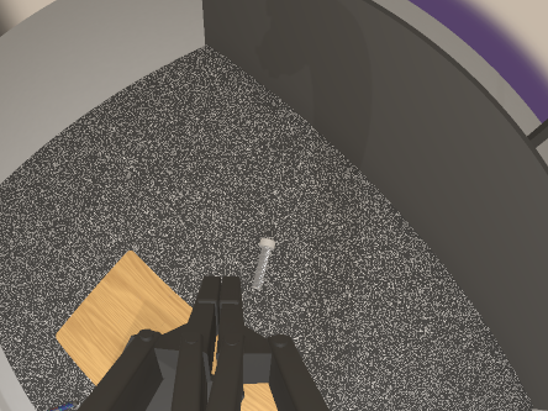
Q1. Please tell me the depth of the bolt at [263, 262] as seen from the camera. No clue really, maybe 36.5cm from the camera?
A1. around 42.1cm

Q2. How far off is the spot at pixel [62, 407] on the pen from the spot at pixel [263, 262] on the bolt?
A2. around 44.8cm

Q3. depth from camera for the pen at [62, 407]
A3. around 27.4cm

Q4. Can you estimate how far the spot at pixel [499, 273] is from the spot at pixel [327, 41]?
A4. around 49.1cm

